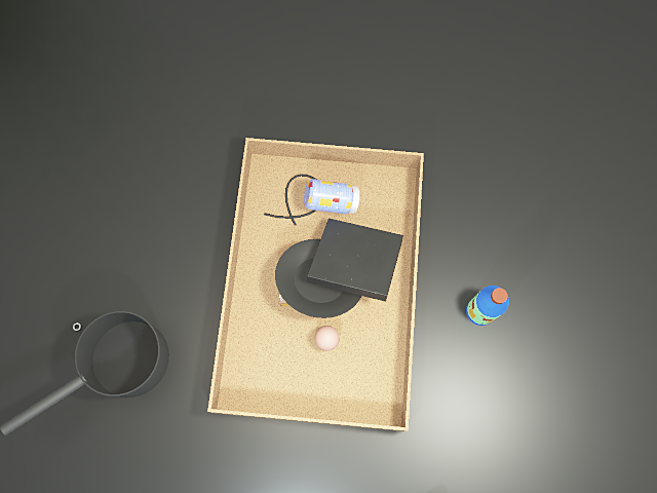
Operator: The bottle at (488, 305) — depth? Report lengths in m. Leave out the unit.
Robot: 1.31
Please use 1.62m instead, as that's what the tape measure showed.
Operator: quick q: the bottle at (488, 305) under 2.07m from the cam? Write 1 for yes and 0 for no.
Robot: 1
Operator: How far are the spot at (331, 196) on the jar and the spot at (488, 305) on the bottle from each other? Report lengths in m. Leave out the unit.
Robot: 0.5
